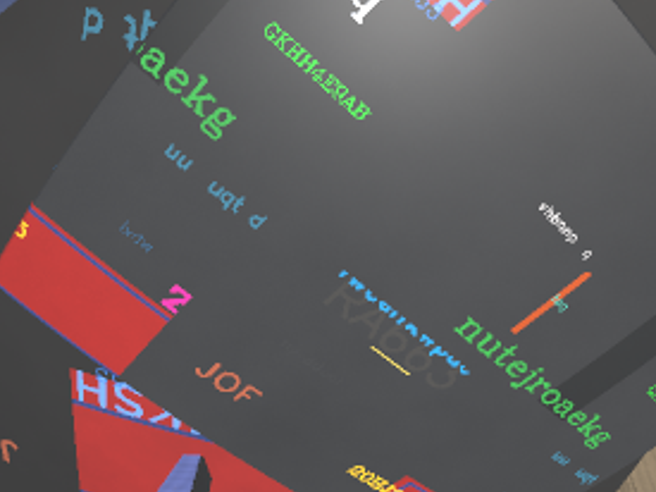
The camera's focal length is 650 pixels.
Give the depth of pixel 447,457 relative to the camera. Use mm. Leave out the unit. 201
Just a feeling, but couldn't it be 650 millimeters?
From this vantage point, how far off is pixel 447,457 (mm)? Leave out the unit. 201
